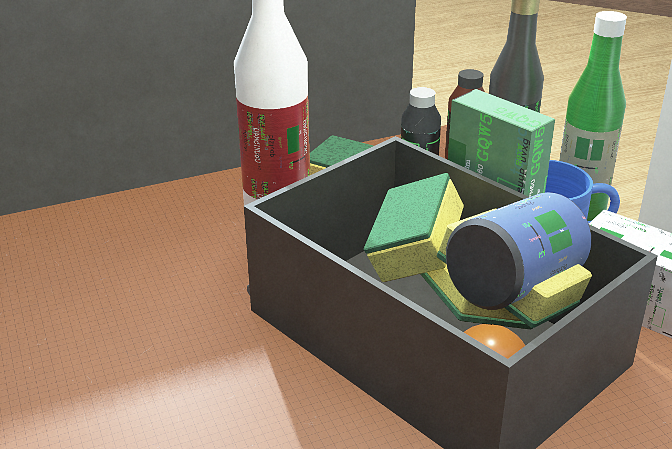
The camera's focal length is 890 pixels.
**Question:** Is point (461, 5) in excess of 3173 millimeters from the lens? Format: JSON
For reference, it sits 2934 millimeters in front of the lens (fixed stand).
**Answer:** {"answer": false}

